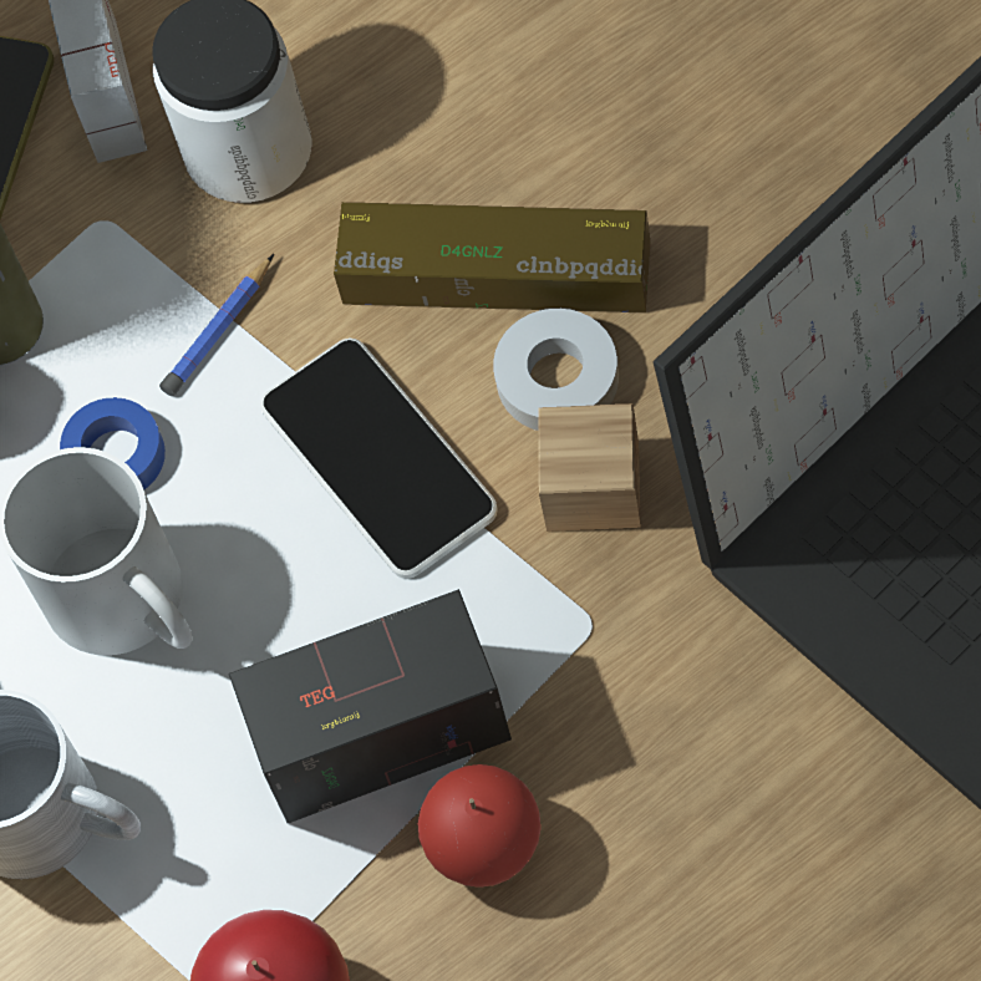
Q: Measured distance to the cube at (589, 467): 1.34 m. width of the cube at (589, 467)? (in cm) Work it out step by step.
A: Depth ≈ 134.0 cm (as stated)
Edges: (539, 469), (639, 465)
Size in pixels = √((639 − 539)² + (469 − 465)²) = 100 px
Focal length ≈ 3340 px
True size = depth × size in pixels ÷ focal length = 134.0 × 100 ÷ 3340 = 4.0 cm
